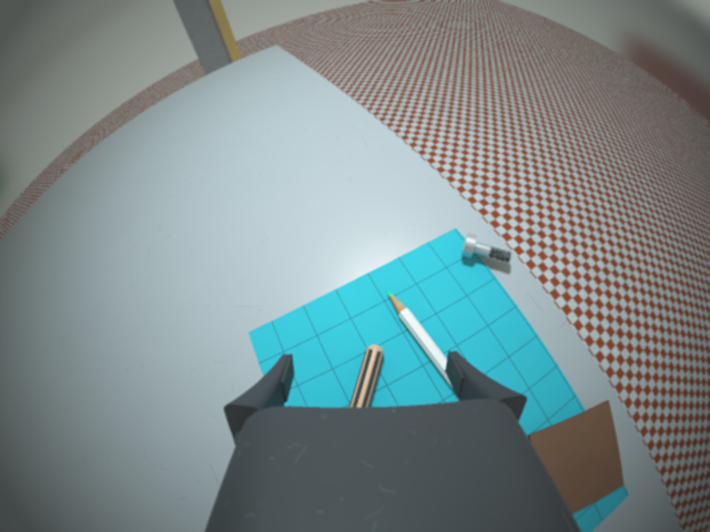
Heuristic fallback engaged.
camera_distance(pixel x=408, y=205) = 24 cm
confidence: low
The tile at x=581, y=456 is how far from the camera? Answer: 16.6 cm
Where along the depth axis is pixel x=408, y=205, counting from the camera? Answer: 32 cm
